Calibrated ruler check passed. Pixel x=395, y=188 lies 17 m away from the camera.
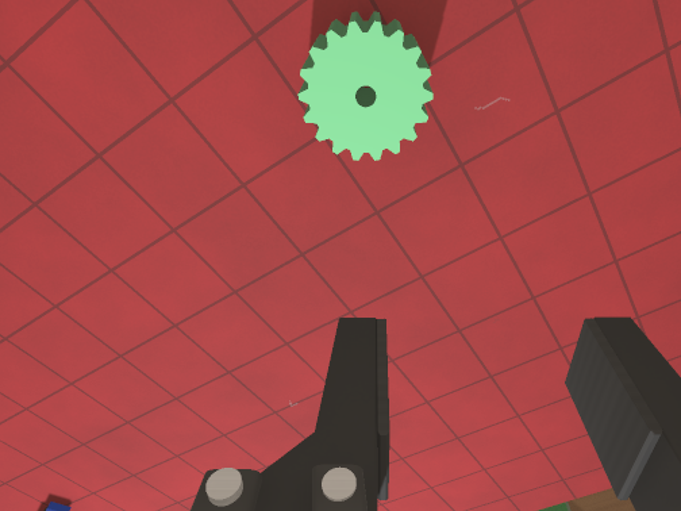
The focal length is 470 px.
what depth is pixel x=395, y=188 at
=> I think there's been a mix-up: it looks like 16.9 centimetres, not 17 m.
